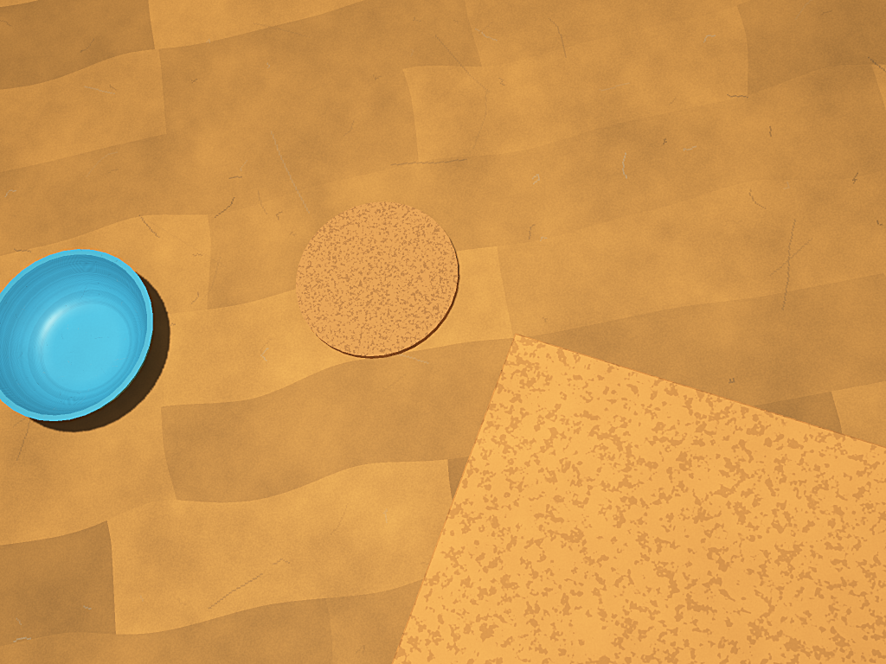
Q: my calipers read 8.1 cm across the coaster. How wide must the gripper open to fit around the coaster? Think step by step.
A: Physical span ≈ 8.1 cm (as stated)
There's nothing to calculate: the width is 8.1 cm.
